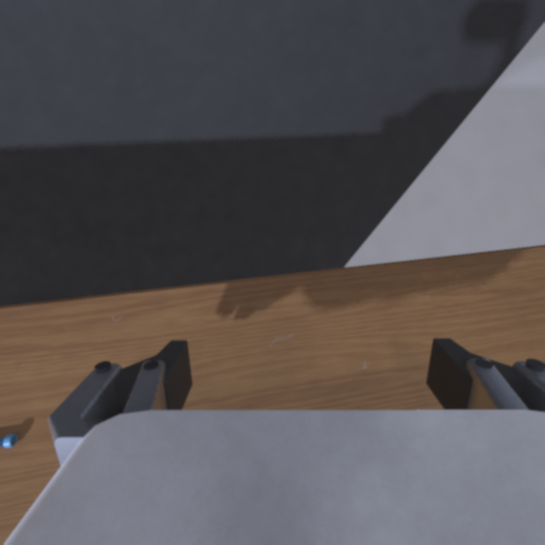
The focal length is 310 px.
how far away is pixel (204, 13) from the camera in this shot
Around 0.313 metres.

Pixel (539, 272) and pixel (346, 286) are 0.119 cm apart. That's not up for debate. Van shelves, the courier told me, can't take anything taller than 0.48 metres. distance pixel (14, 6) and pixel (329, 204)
Around 0.548 metres.

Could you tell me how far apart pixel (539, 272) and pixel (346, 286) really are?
I think there's been a mix-up: it looks like 0.119 metres, not 0.119 cm.

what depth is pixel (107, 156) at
Around 0.462 metres.

